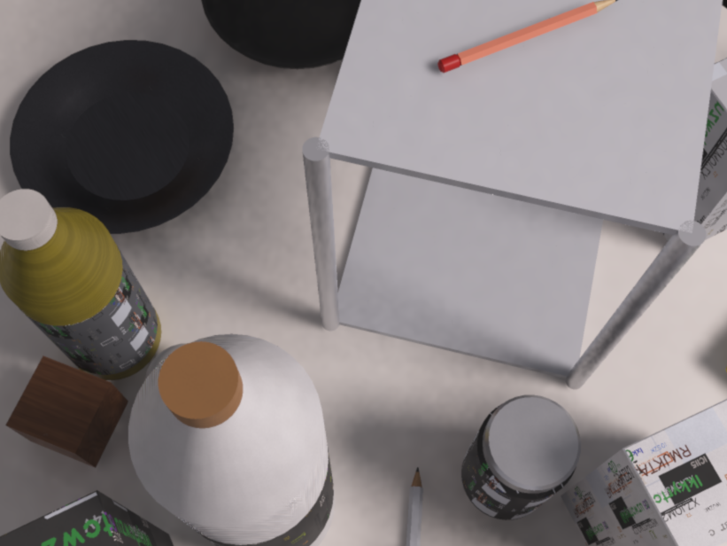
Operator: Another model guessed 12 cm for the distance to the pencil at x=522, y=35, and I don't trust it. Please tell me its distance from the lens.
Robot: Along the camera's viewing axis, the pencil at x=522, y=35 is 46.8 cm out.
